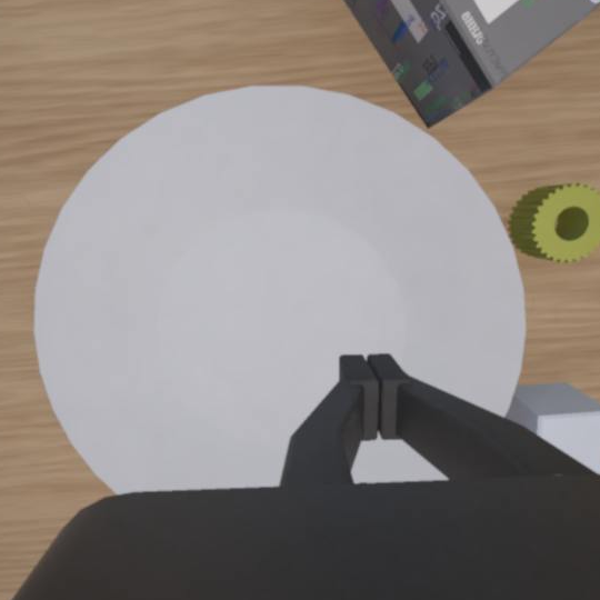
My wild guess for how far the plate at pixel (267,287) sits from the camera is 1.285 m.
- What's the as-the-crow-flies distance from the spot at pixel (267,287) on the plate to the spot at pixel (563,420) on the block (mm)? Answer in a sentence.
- In the real scene, the spot at pixel (267,287) on the plate and the spot at pixel (563,420) on the block are separated by 134 mm, point to point.
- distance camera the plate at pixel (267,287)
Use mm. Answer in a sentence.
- The depth at the plate at pixel (267,287) is 173 mm.
